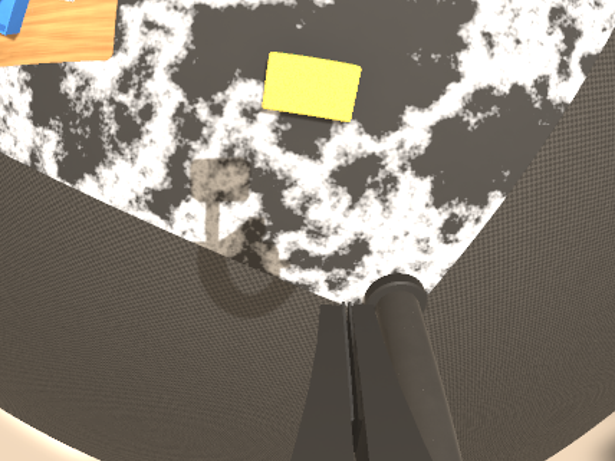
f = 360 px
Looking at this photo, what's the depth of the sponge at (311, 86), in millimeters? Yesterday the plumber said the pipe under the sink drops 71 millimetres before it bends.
334 millimetres, roughly.
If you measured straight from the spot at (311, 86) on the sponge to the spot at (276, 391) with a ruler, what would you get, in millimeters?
Around 2062 millimetres, point to point.
